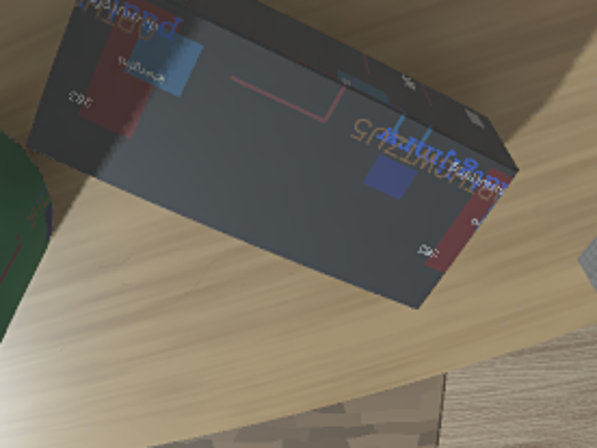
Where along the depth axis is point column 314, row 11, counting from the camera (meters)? Approx. 0.211 meters.
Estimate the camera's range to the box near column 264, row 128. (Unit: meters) Approx. 0.189 meters.
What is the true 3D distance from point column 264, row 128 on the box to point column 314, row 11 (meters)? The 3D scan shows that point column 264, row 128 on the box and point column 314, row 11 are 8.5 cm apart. 0.085 meters.
